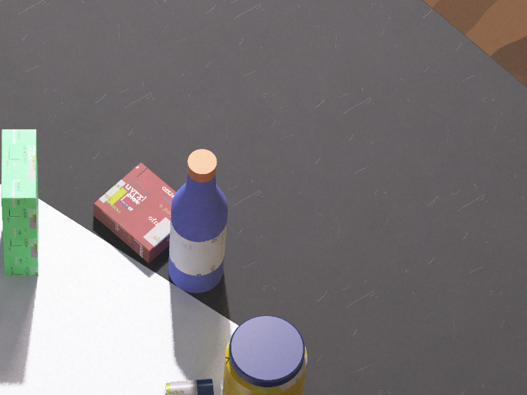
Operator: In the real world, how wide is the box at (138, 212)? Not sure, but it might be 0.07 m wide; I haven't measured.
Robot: 0.08 m
